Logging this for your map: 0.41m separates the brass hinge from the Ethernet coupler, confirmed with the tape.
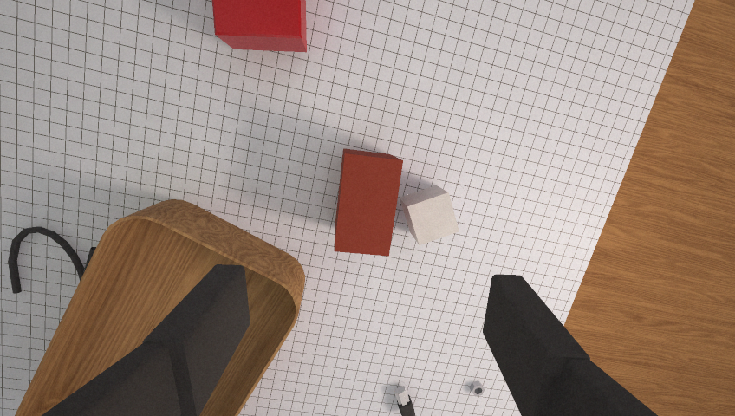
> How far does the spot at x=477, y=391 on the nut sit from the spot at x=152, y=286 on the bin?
0.341m.
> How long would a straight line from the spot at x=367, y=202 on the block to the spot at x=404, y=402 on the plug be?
0.231m.
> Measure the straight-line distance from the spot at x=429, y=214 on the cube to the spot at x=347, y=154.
0.087m.
